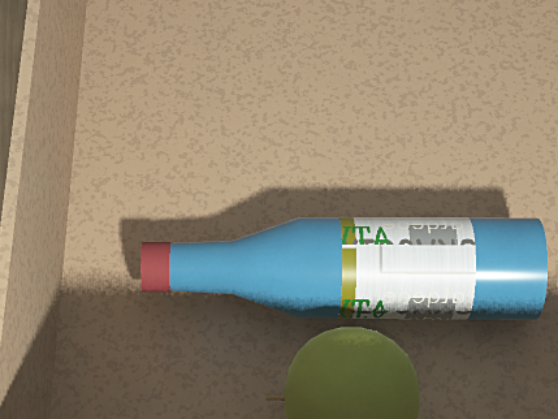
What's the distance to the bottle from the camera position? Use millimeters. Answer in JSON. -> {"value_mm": 747}
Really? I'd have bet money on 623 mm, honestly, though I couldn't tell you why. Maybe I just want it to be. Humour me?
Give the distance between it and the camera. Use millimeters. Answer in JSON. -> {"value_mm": 747}
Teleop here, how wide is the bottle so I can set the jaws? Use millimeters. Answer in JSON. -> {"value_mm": 58}
